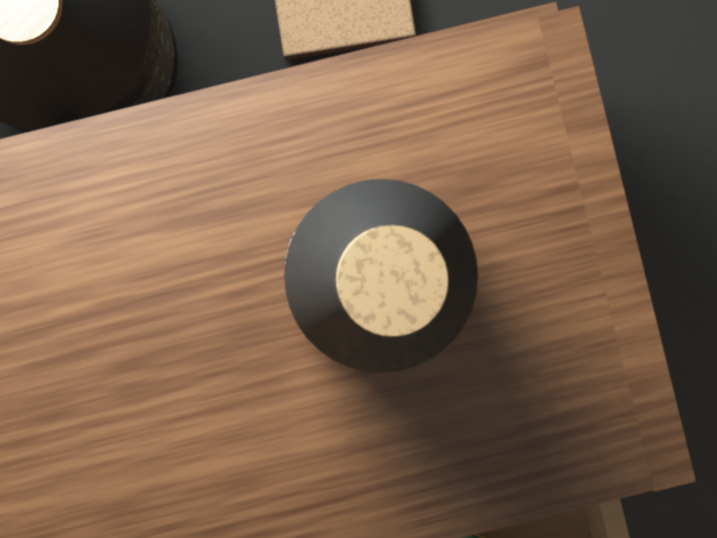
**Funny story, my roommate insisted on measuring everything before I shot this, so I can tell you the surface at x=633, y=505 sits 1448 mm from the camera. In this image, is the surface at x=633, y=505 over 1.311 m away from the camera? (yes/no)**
yes

